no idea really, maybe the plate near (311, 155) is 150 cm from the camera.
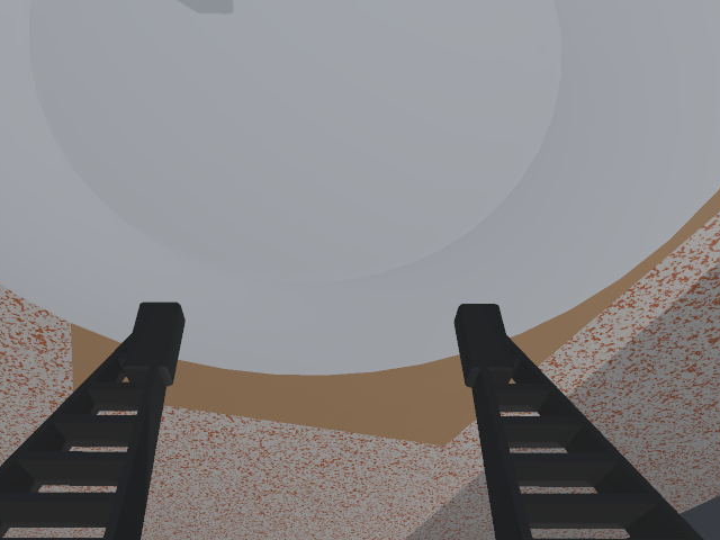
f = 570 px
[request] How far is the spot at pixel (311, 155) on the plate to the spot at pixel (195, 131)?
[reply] 3.7 cm
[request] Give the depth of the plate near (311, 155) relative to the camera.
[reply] 18.2 cm
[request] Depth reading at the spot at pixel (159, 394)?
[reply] 11.6 cm
